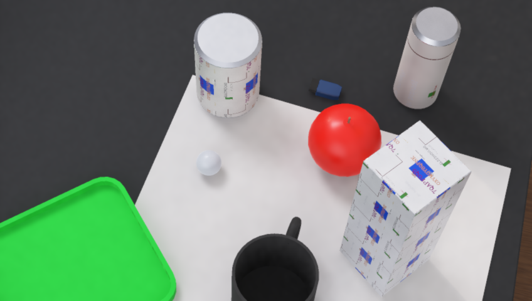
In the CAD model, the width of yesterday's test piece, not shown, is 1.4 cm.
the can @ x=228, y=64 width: 7.2 cm
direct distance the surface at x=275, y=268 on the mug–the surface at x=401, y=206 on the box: 21.6 cm
